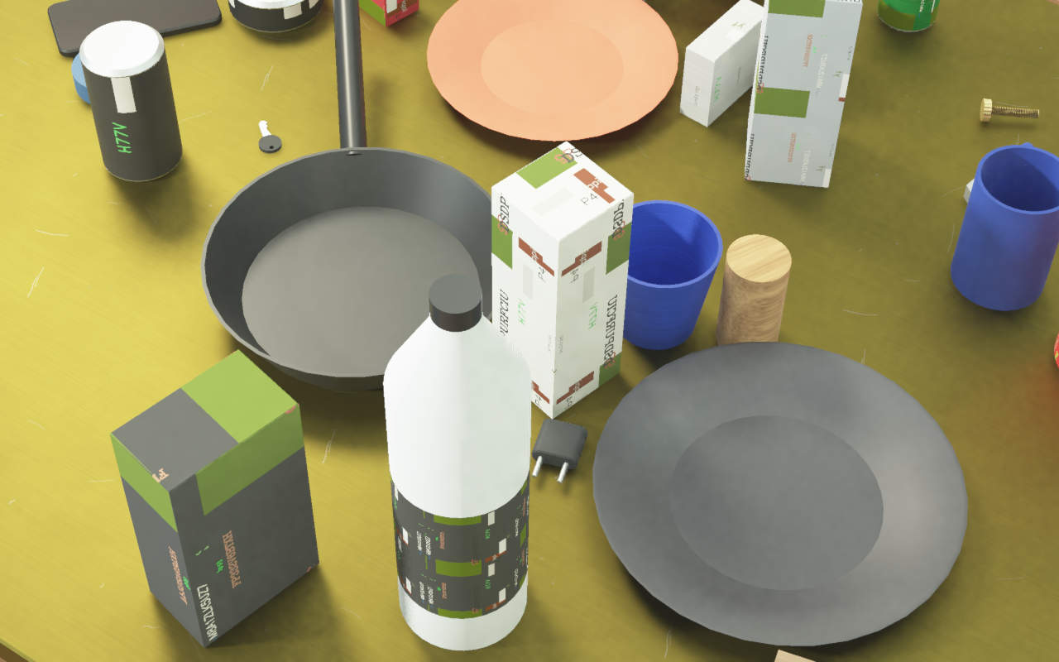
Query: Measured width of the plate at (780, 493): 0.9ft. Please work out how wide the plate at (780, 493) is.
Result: 0.9ft
